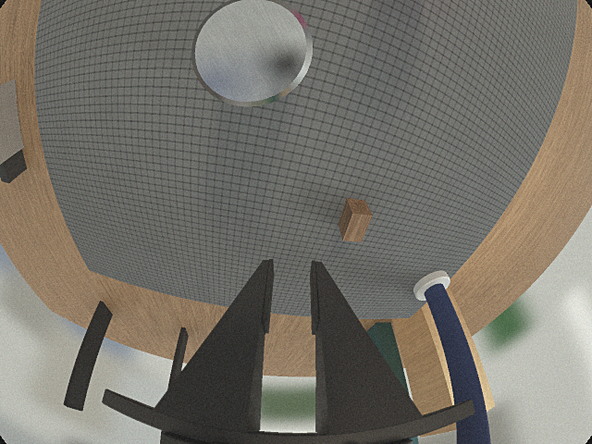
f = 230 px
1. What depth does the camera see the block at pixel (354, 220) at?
~279 mm
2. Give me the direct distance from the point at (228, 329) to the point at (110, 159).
~323 mm
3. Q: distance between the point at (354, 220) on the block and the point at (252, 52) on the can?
~224 mm
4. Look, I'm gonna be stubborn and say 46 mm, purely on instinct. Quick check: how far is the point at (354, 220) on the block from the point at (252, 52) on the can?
~224 mm
